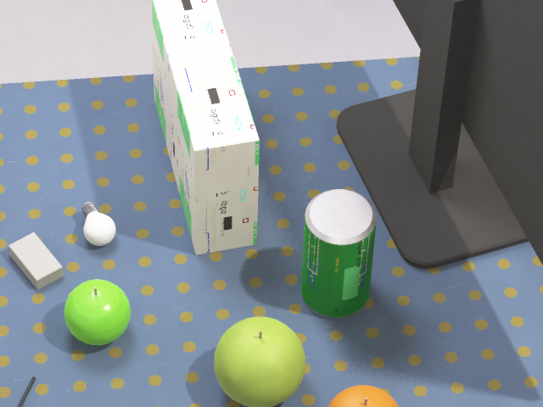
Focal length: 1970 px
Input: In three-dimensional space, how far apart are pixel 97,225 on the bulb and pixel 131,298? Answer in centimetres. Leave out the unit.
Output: 8
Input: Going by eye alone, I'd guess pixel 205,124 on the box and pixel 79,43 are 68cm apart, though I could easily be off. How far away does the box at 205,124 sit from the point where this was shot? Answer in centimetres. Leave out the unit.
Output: 183
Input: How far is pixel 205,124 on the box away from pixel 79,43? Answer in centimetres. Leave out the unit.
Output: 139
